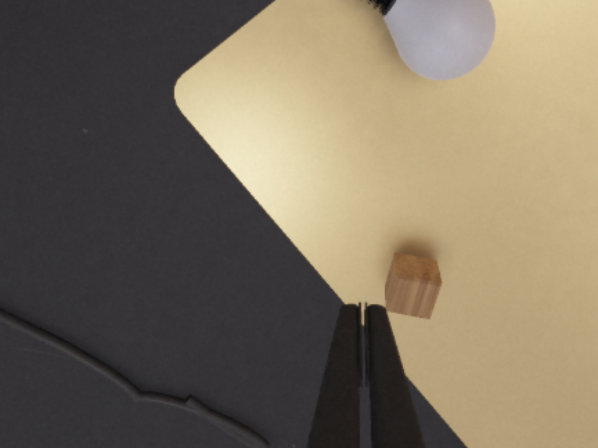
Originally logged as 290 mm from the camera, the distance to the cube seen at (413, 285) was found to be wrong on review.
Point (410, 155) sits 221 mm from the camera.
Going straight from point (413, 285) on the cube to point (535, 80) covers 106 mm.
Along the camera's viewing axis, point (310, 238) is 249 mm out.
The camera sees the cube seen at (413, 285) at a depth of 229 mm.
